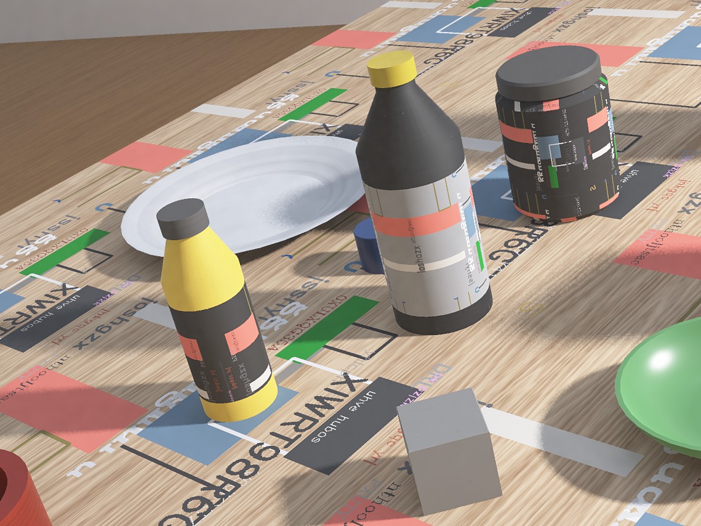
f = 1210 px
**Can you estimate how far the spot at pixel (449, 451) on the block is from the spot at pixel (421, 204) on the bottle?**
approximately 19 cm

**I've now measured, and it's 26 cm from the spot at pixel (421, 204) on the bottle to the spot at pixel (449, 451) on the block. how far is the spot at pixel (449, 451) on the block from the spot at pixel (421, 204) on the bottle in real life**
26 cm

